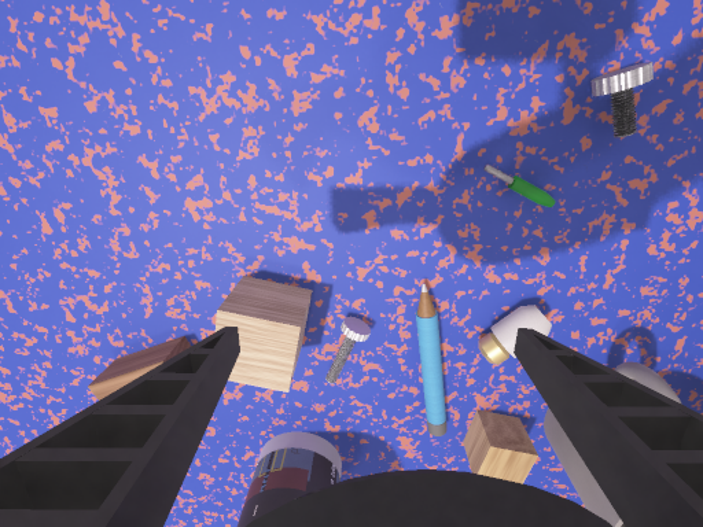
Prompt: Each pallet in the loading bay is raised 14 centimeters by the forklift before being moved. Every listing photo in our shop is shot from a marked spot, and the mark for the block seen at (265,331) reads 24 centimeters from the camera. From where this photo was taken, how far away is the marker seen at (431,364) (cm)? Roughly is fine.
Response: 29

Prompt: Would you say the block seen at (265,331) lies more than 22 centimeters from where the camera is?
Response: Yep.

